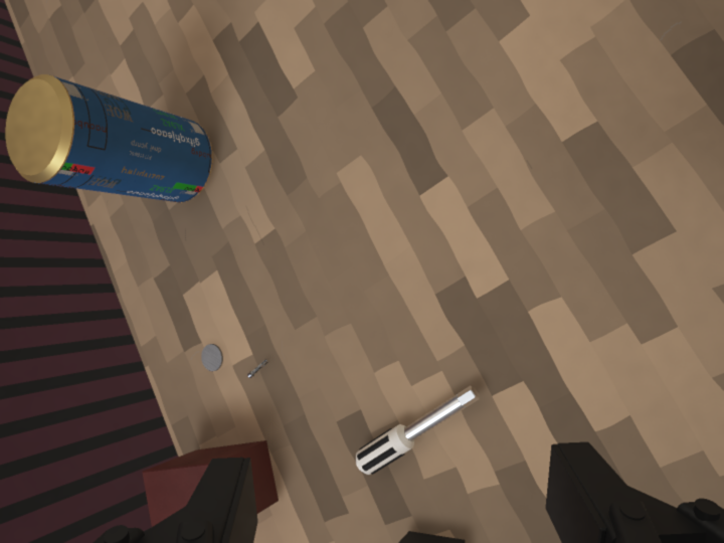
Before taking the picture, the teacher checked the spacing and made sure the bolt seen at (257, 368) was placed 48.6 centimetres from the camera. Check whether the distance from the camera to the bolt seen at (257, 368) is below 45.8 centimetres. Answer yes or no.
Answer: no
